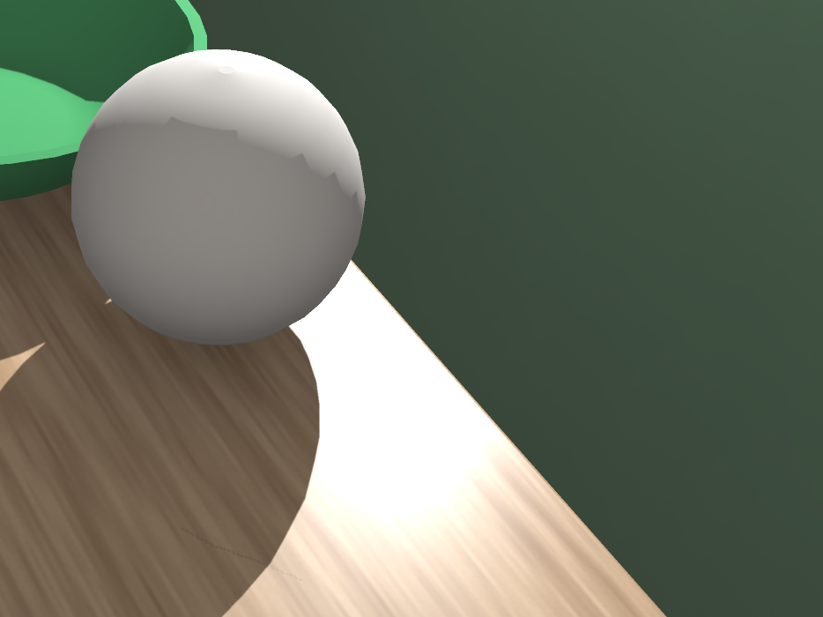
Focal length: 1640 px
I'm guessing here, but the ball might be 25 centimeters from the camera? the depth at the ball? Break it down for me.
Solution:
True size ≈ 5.5 cm
Opposite edges: (78, 244), (357, 151)
Size in the image = sqrt((357 - 78)^2 + (244 - 151)^2) = 294 px
Distance = focal length * true size / size in the image = 1640 * 5.5 / 294 = 30.7 cm
